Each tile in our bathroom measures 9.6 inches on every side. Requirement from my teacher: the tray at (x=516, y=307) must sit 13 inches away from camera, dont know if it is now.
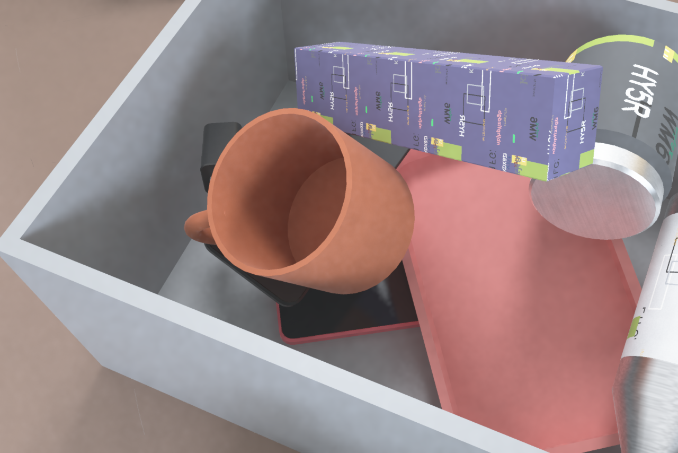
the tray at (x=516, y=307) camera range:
17.4 inches.
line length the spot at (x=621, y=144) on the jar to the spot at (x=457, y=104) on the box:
3.6 inches.
